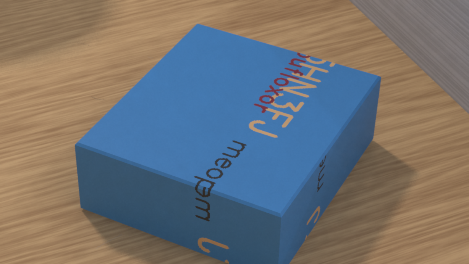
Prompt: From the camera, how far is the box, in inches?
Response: 13.6

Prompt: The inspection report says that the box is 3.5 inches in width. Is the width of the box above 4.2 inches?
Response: no

